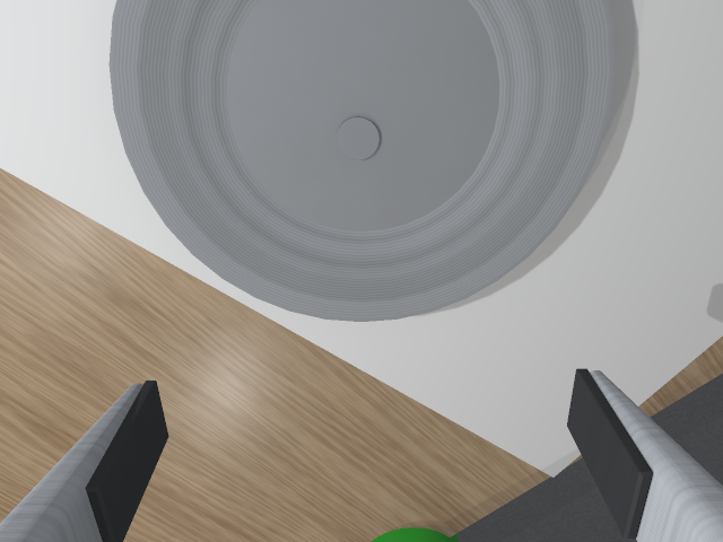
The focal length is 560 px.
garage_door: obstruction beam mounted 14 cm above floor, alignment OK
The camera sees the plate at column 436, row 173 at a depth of 32.4 cm.
